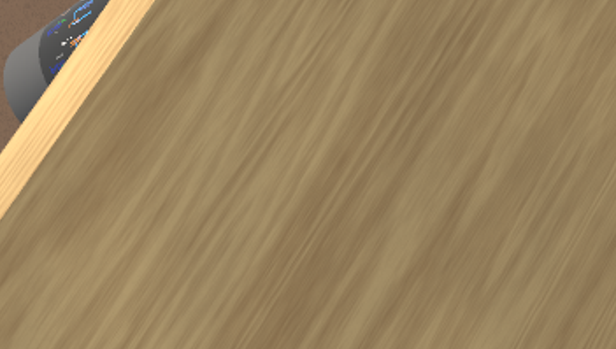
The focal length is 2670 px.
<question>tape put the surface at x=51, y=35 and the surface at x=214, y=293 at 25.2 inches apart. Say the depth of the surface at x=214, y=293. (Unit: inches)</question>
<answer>23.5 inches</answer>
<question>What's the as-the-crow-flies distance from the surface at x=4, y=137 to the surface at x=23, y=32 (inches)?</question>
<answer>2.3 inches</answer>
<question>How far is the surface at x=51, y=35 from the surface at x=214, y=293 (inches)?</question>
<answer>25.2 inches</answer>
